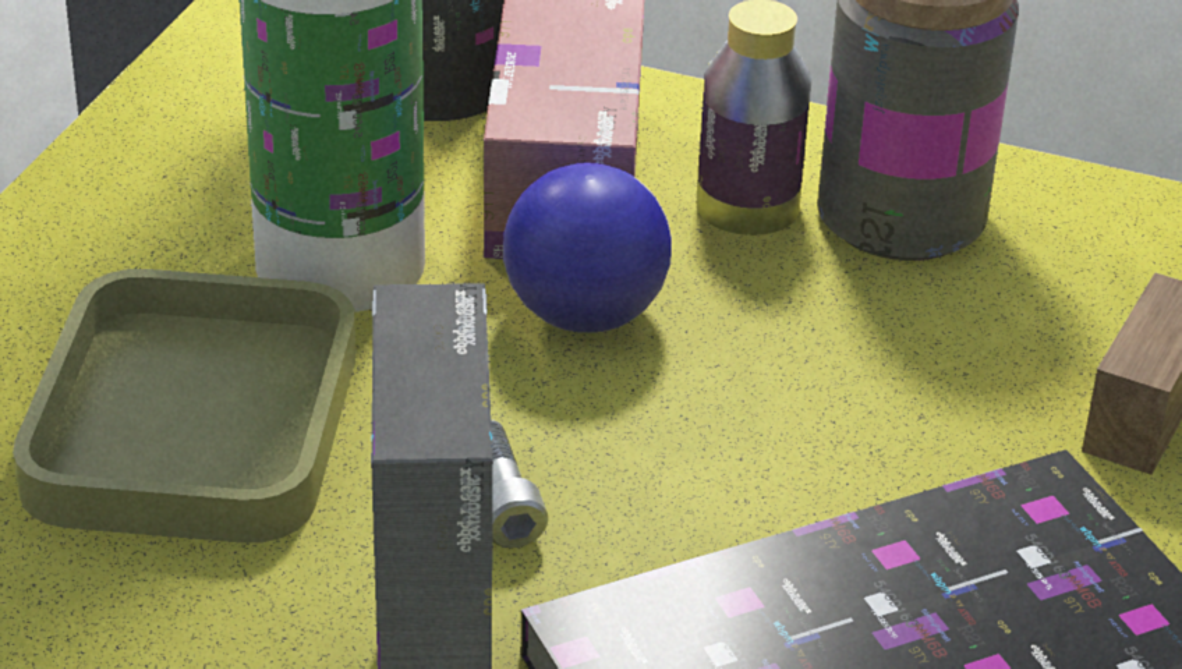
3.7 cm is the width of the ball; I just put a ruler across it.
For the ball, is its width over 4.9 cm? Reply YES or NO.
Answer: NO.
